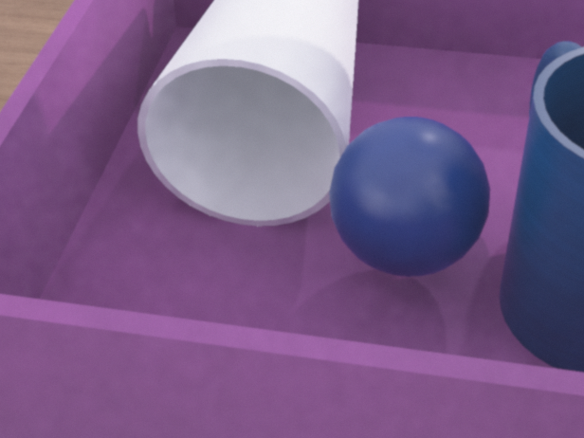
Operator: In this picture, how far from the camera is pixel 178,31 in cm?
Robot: Approximately 50.3 cm
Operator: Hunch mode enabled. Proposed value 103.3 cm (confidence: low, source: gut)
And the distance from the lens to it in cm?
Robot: Approximately 50.3 cm
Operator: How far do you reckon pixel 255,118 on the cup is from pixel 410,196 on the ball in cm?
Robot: Approximately 12.6 cm
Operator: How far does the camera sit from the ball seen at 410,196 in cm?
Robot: Approximately 32.6 cm
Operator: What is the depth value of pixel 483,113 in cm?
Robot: Approximately 44.9 cm
